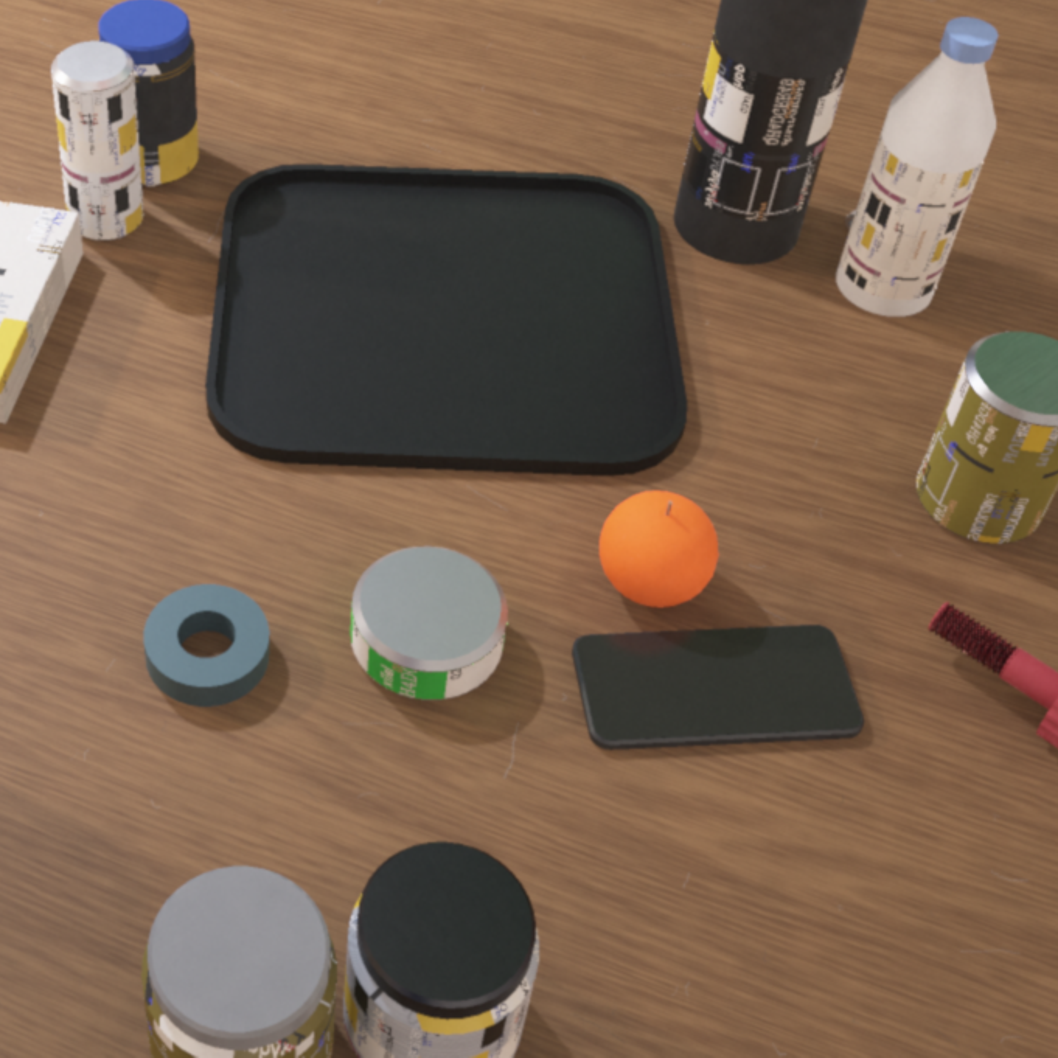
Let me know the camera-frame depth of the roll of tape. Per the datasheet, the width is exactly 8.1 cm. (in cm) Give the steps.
Physical span = 8.1 cm, as given
Edges: (145, 645), (267, 645)
Span in pixels = 267 − 145 = 122 px
Focal length ≈ 1720 px
Distance from the camera = focal length × physical span / span in pixels = 1720 × 8.1 / 122 = 114.2 cm
